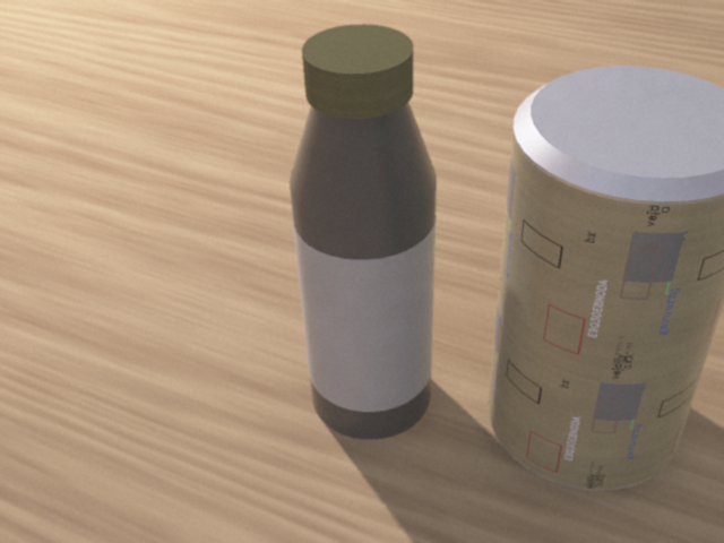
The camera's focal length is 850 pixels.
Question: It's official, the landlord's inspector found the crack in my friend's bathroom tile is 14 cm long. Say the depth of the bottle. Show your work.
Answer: Actual span ≈ 4.2 cm
Opposite edges: (294, 231), (434, 231)
Span in pixels = 434 - 294 = 140 px
Distance = focal length × actual span / span in pixels = 850 × 4.2 / 140 = 25.5 cm
